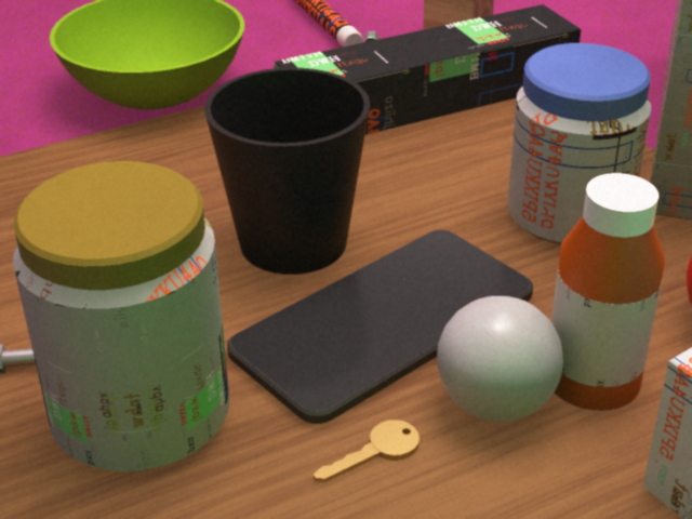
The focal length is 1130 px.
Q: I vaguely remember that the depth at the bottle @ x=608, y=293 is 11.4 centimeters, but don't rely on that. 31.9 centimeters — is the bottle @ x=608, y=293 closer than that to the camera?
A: no
